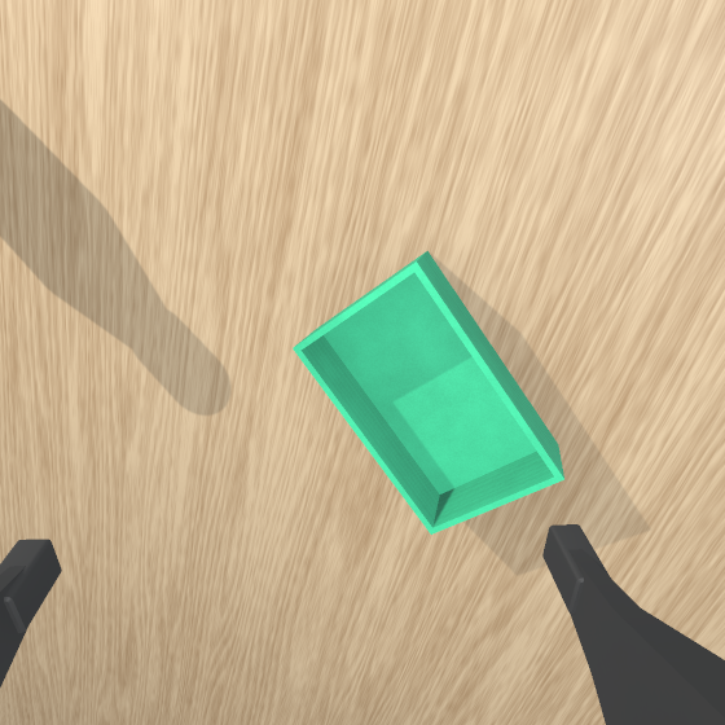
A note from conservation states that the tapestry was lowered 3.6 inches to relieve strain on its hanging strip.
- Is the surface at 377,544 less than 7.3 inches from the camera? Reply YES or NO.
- NO
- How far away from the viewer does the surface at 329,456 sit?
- 10.5 inches
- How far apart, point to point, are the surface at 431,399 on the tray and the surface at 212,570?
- 7.7 inches
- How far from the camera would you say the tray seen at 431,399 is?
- 9.2 inches
